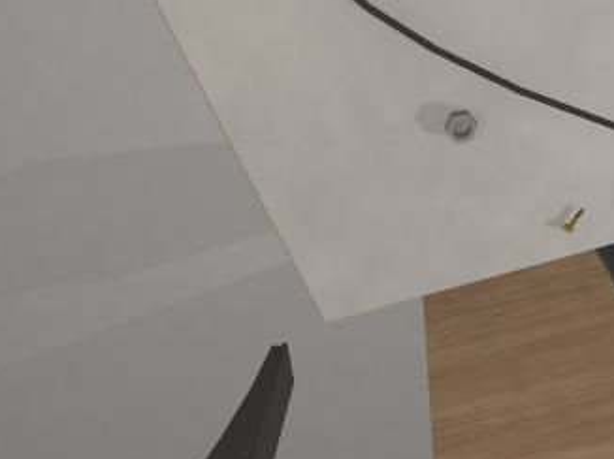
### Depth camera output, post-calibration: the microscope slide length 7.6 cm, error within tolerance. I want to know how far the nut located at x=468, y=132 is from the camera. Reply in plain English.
The camera is 31.5 cm from the nut located at x=468, y=132.

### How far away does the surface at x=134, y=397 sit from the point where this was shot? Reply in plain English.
Looks like 164.2 cm.

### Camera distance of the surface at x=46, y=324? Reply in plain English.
Maybe 154.2 cm.

